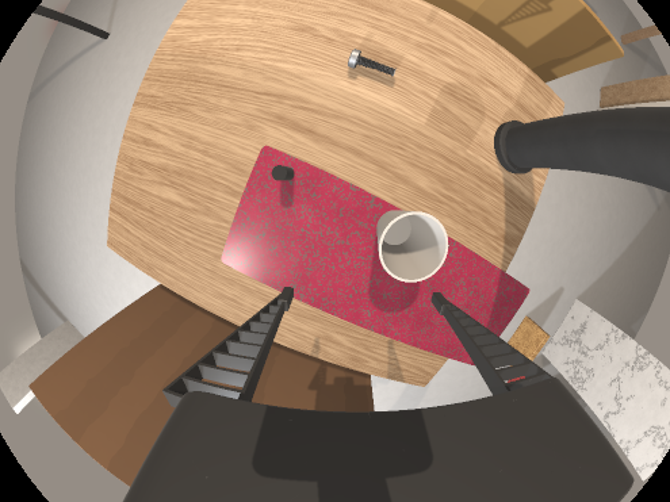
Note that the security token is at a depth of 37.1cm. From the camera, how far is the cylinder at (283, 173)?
28.6cm.
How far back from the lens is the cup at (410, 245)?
32.7cm.
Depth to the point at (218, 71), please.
28.3cm.
